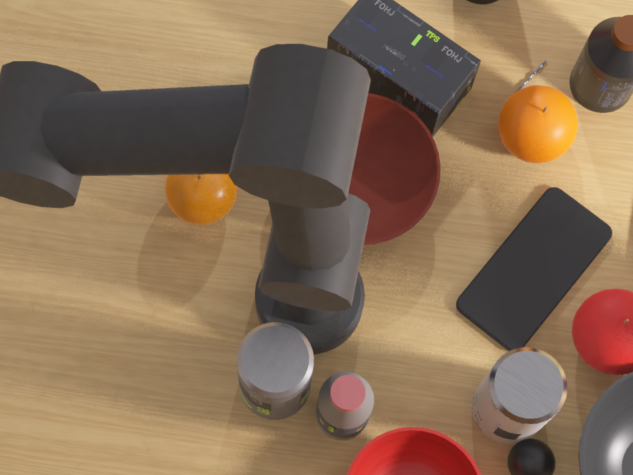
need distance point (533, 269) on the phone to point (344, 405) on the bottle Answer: Approx. 0.26 m.
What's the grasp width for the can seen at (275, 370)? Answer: Approx. 0.06 m.
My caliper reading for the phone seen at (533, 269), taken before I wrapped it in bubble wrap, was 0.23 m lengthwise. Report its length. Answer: 0.23 m.
